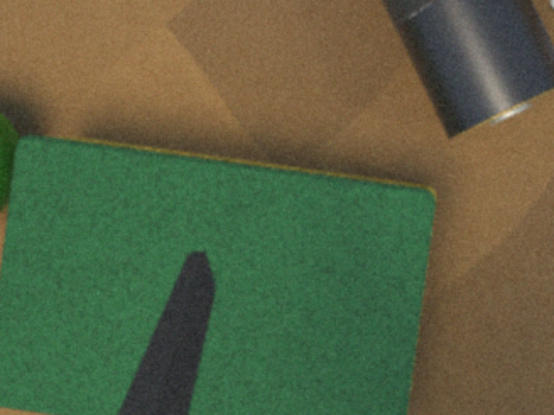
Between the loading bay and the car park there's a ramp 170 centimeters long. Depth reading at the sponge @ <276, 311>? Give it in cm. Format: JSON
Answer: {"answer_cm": 18}
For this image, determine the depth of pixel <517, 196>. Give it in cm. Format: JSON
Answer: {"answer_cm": 19}
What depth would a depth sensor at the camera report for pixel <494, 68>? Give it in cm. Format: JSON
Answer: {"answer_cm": 16}
